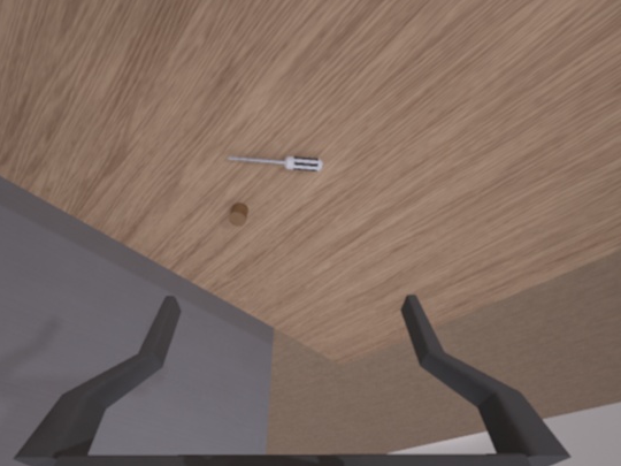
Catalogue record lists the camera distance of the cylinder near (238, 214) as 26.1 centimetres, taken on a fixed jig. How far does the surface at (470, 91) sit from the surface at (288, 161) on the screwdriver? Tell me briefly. I get 14.3 centimetres.
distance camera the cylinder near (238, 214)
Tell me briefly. 26.1 centimetres from the camera.
